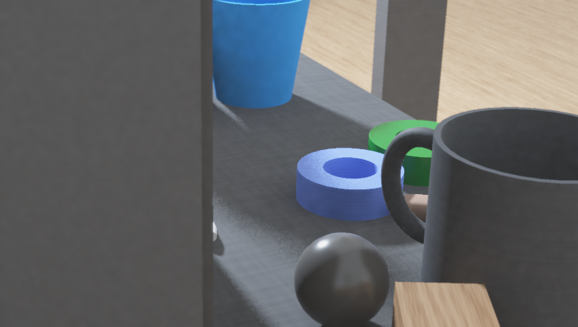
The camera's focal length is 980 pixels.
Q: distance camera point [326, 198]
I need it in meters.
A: It's about 0.543 meters away.
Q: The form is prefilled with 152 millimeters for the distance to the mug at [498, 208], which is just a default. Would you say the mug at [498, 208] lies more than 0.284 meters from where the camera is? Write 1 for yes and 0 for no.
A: 1
